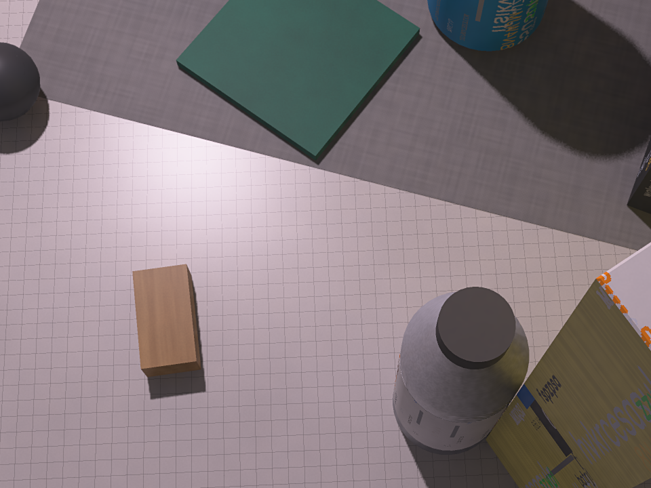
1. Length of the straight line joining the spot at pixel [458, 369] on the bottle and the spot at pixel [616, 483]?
roughly 8 cm
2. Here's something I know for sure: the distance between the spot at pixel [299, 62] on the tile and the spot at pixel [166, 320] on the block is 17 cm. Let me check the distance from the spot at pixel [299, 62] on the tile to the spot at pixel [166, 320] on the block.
17 cm
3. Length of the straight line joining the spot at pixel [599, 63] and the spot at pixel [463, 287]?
roughly 16 cm
